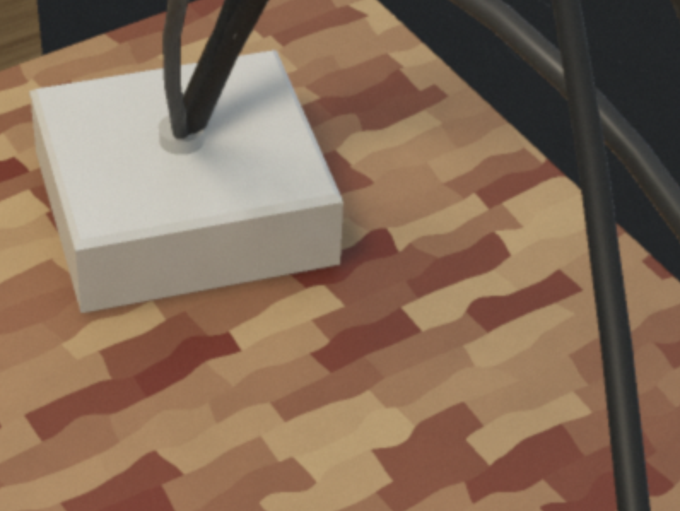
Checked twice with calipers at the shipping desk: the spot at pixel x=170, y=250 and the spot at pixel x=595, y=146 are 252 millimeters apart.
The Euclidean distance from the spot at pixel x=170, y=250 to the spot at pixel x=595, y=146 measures 252 millimeters.
